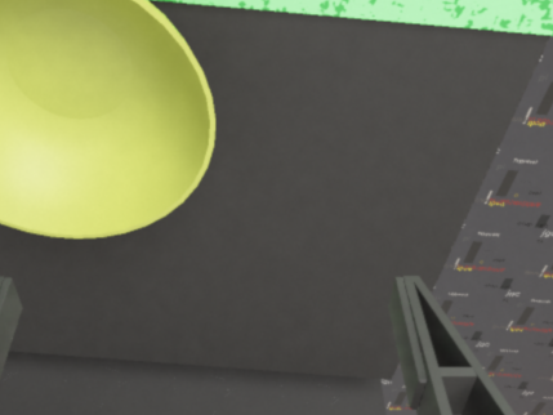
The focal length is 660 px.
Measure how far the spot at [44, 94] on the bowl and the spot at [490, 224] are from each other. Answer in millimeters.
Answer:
1125 millimetres
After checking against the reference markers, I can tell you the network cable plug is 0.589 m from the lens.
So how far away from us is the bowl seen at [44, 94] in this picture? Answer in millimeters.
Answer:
422 millimetres
